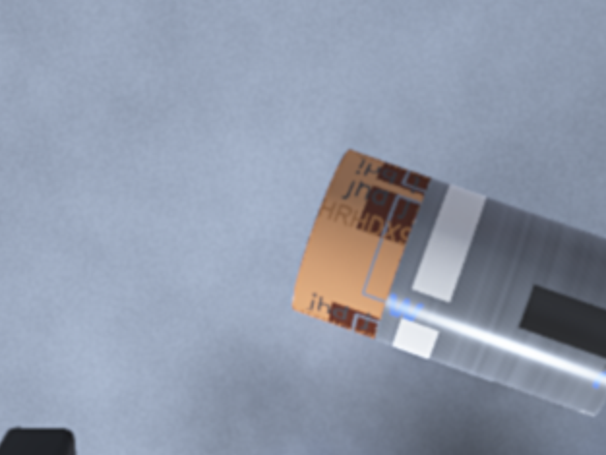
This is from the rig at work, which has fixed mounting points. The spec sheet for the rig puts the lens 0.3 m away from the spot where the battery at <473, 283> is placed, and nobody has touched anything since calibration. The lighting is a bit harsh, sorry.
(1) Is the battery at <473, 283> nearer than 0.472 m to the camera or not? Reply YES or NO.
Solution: YES
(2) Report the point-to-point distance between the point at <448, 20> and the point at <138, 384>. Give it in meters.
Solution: 0.131
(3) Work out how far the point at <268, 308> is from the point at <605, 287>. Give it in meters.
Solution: 0.095
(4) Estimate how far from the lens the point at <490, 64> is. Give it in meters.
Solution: 0.346
